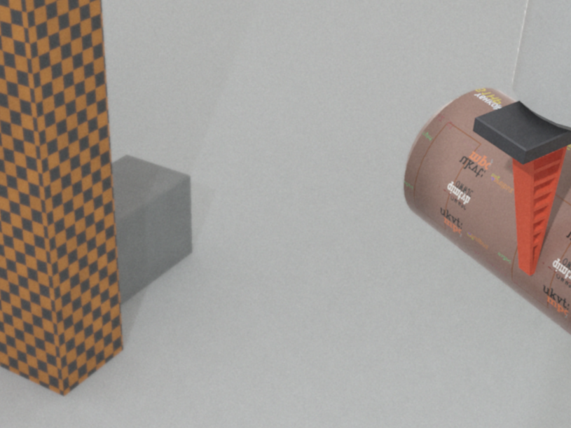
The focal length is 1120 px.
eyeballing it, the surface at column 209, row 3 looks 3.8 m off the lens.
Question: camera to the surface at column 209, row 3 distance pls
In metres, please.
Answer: Around 4.015 m.

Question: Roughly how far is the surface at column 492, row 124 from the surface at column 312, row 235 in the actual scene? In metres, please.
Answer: Around 2.291 m.

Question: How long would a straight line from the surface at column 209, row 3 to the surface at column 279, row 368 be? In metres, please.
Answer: Around 2.106 m.

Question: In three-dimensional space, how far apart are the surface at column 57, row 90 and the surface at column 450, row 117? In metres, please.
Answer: Around 1.481 m.

